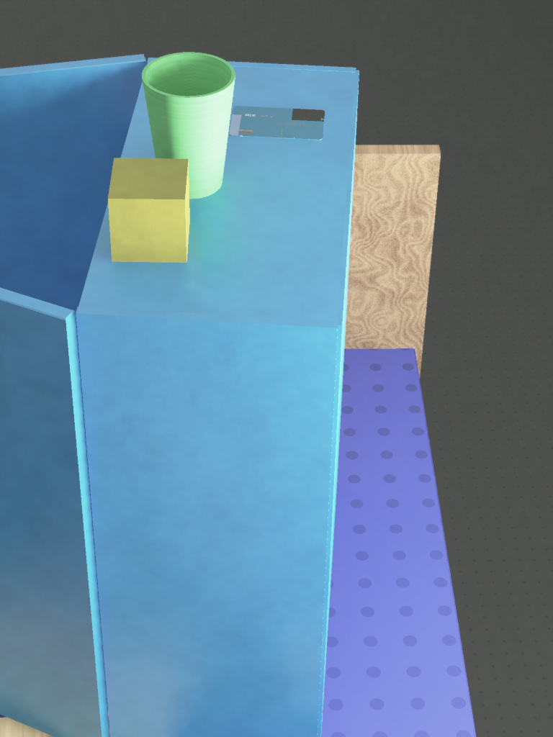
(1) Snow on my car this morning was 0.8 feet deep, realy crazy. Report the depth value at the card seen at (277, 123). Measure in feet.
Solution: 4.8 feet.
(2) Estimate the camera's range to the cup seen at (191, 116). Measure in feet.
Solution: 4.3 feet.
